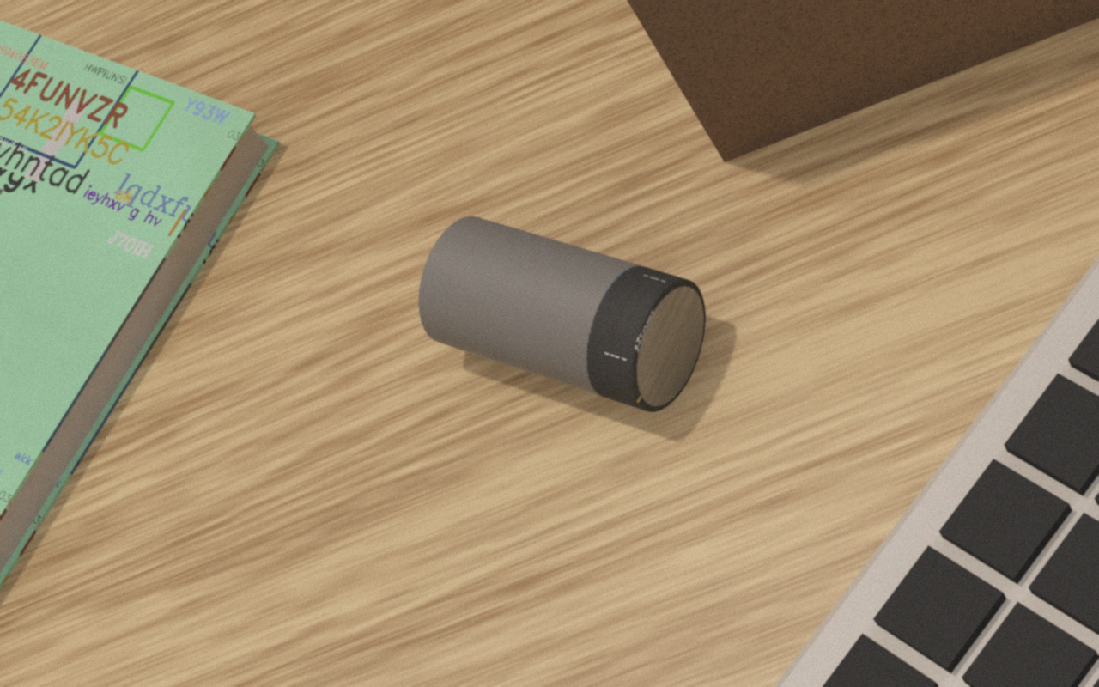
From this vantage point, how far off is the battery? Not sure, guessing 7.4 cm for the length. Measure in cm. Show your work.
Physical size ~ 5.5 cm
Edge pixels: (425, 265), (698, 355)
Apparent size = sqrt((698 - 425)**2 + (355 - 265)**2) = 287 px
Focal length ~ 2510 px
Distance = focal length * physical size / apparent size = 2510 * 5.5 / 287 = 48.1 cm
